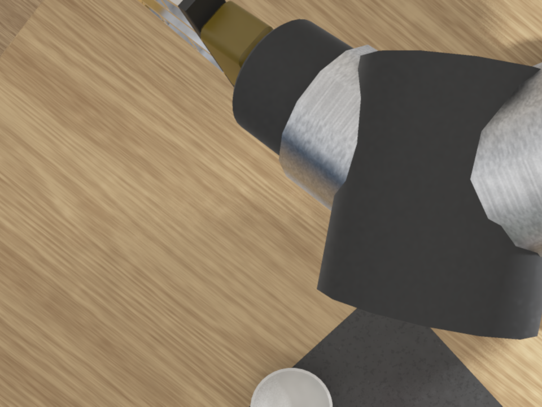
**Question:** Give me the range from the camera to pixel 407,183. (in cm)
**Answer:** 31.3

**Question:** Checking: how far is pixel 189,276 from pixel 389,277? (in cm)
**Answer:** 53.9

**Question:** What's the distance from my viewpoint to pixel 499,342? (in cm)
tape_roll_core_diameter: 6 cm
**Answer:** 84.3

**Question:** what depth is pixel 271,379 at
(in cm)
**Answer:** 82.6

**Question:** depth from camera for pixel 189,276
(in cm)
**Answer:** 83.3

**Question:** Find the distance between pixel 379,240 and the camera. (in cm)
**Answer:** 31.8

